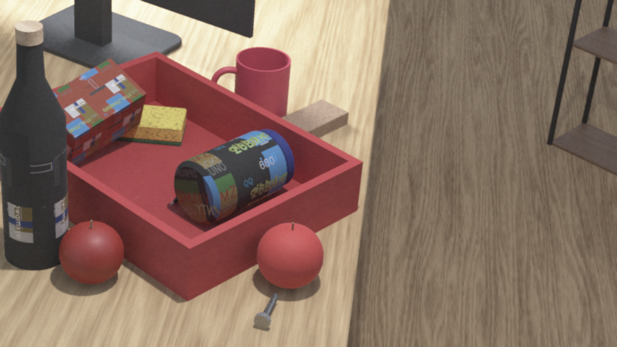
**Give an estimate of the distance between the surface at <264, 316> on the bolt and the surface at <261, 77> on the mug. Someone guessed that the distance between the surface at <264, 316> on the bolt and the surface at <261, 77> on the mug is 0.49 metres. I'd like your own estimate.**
I'd say 0.47 metres.

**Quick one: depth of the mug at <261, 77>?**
1.84 metres, roughly.

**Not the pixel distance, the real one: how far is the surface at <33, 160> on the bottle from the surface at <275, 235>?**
approx 0.29 metres

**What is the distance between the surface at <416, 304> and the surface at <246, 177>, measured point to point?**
Straight line: 1.21 metres.

